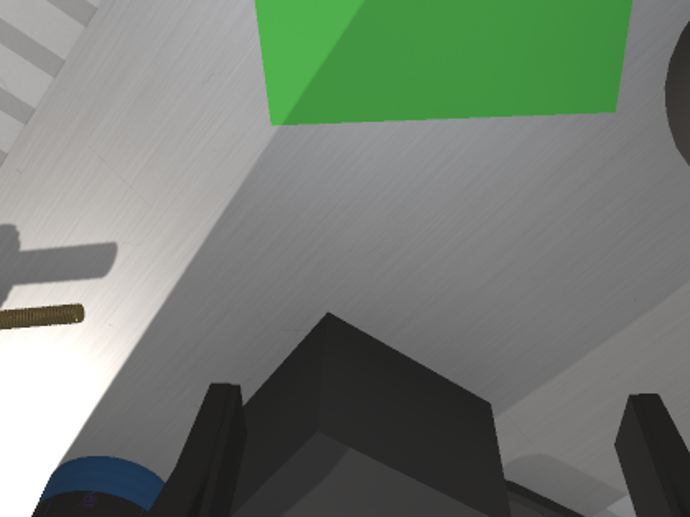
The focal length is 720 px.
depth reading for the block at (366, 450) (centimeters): 18.8
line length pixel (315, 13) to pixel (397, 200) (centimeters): 5.5
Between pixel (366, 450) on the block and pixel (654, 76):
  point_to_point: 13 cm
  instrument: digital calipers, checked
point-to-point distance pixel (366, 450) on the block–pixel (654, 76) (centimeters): 13
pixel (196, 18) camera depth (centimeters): 18.7
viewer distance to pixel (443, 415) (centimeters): 23.9
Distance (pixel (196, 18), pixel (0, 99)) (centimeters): 6.2
